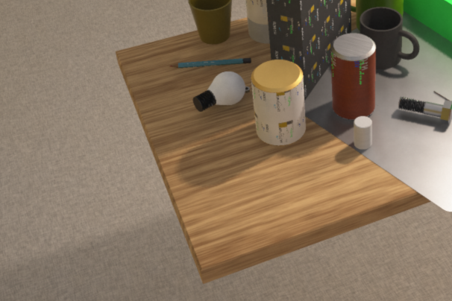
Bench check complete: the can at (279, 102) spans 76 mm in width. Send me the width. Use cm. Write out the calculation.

Actual size = 7.6 cm (given)
No estimate is needed, so the answer is 7.6 cm.
